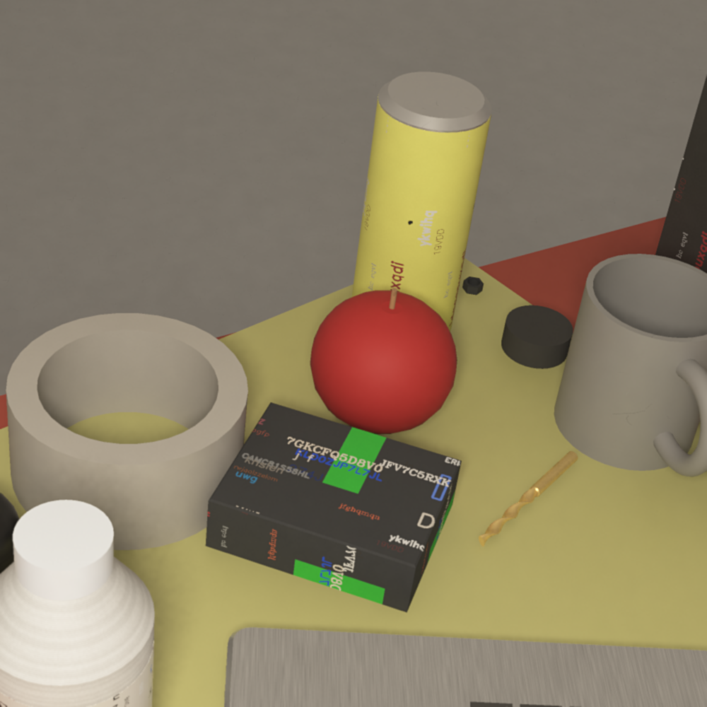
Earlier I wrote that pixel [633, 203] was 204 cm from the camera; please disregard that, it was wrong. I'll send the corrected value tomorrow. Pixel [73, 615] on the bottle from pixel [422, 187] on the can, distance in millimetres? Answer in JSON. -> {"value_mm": 296}
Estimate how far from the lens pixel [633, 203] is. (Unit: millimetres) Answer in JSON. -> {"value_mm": 2589}
